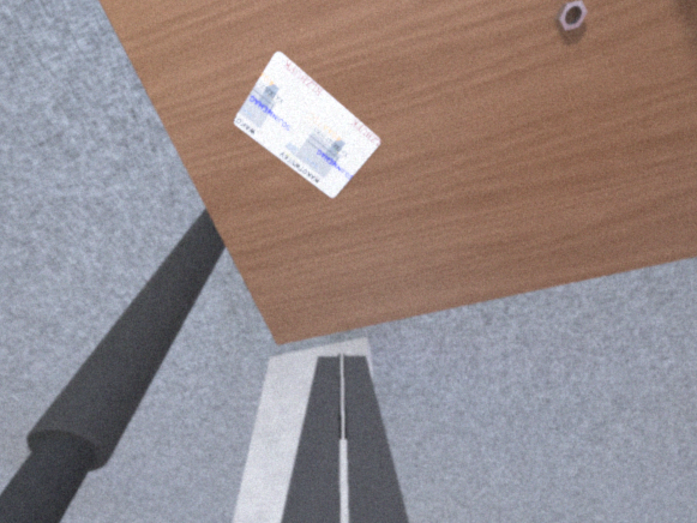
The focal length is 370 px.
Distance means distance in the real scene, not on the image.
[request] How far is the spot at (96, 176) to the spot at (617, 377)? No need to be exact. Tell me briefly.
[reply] Approximately 229 centimeters.
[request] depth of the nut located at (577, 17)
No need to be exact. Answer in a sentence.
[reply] The depth is 22 centimeters.
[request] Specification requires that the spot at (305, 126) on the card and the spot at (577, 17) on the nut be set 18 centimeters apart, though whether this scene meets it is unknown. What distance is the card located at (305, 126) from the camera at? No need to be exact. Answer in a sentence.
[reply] The depth is 25 centimeters.
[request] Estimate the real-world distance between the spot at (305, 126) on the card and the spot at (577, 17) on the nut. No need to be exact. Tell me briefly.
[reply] Close to 17 centimeters.
